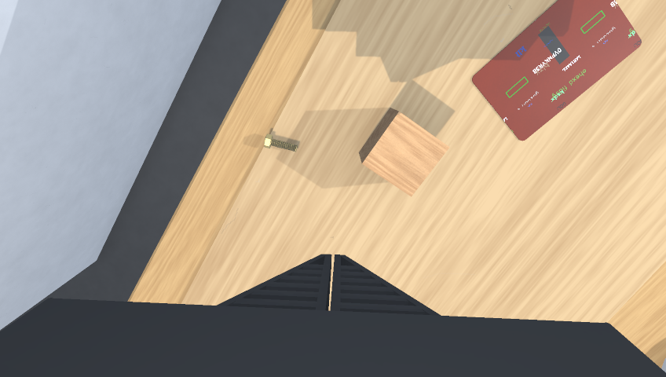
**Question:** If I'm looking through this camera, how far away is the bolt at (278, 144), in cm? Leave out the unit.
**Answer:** 22.3

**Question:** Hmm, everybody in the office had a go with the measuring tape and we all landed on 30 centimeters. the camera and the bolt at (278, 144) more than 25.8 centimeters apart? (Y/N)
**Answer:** Y

